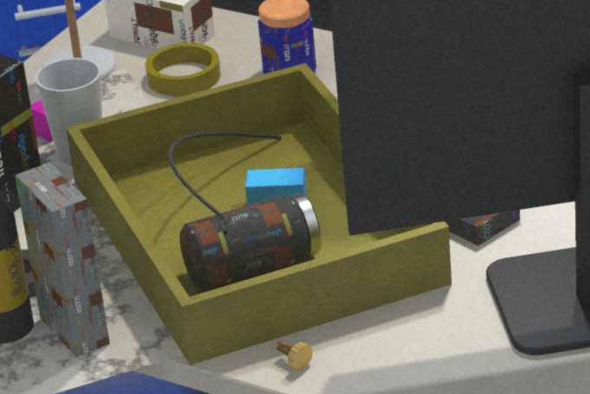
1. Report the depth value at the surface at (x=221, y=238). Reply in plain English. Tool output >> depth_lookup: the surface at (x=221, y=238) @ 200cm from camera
I'll go with the given 200cm.
